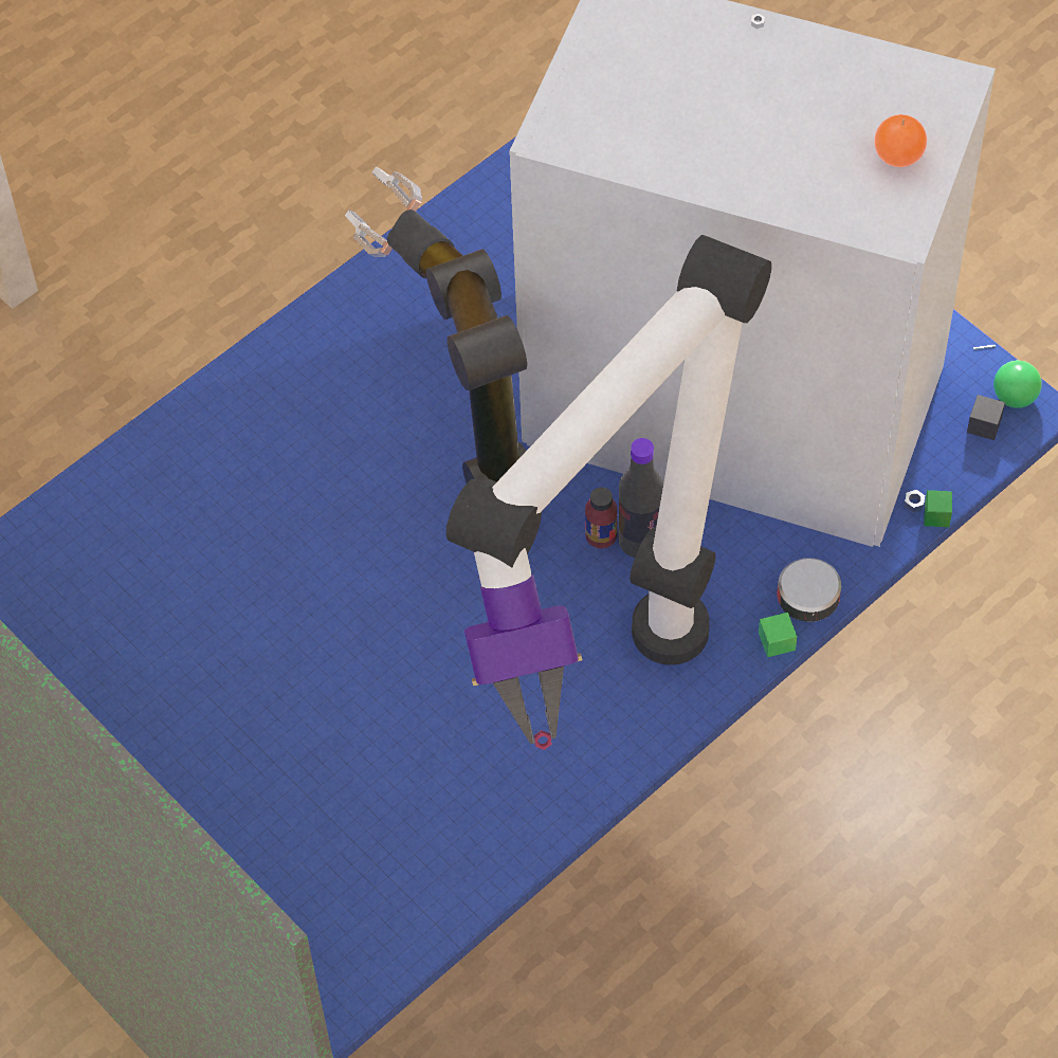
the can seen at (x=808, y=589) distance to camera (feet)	12.8
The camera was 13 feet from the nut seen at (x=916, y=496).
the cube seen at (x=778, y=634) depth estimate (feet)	12.5
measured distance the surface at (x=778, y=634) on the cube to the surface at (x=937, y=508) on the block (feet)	1
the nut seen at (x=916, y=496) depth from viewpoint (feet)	13
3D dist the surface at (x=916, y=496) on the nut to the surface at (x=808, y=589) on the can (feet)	0.7
